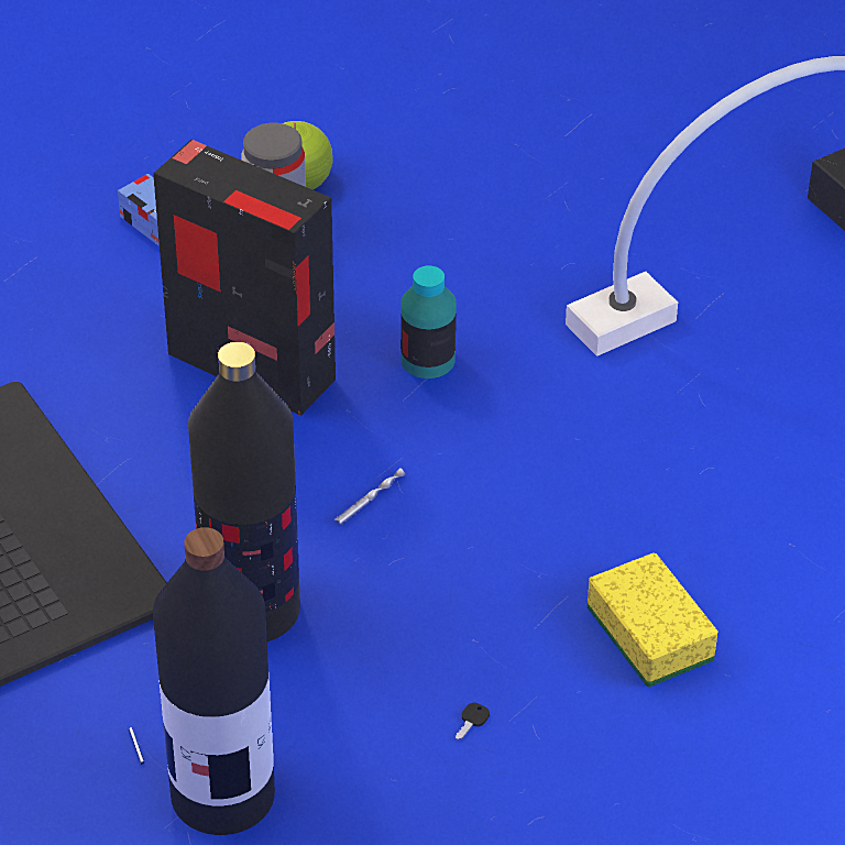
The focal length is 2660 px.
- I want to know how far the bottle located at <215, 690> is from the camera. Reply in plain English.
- About 6.8 feet.
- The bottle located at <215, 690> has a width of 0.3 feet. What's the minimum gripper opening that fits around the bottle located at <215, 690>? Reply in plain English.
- 0.3 feet wide.
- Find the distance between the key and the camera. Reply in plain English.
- The camera is 7.9 feet from the key.
